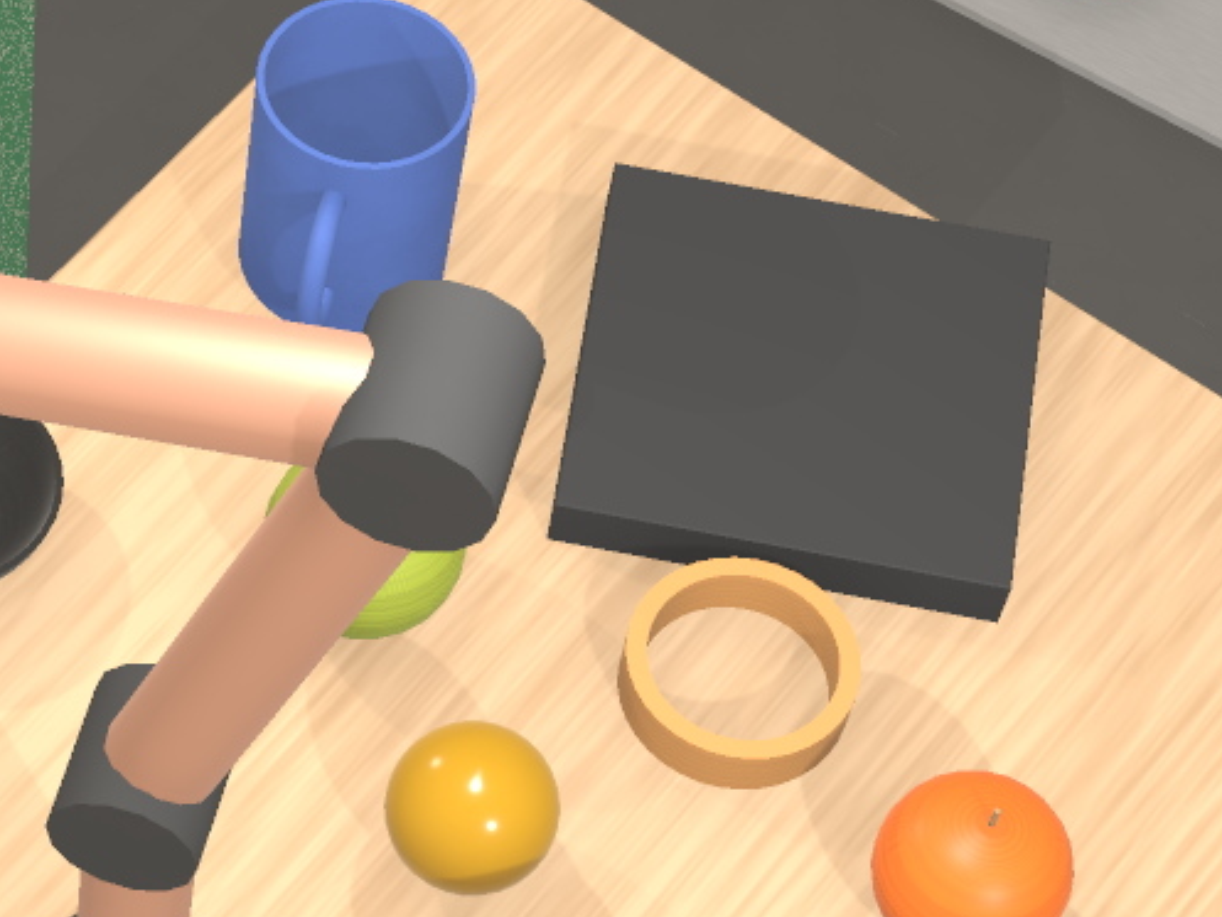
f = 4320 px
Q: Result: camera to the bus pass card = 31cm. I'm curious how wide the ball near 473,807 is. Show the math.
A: Distance from the camera ≈ 161.9 cm
Endpoints: (384, 807), (559, 807)
Apparent size = 559 - 384 = 175 px
Actual size = distance from the camera × apparent size / focal length = 161.9 × 175 / 4320 = 6.6 cm
